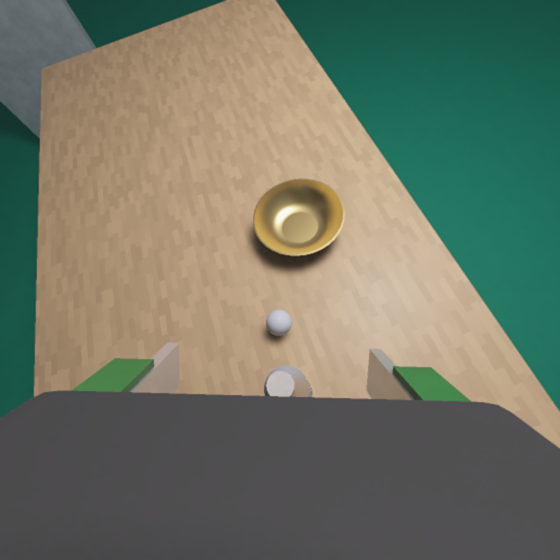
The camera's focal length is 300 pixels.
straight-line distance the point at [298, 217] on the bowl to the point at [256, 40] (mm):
633
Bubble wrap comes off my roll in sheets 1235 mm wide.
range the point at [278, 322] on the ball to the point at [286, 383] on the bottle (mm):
159
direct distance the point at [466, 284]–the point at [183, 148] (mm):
674
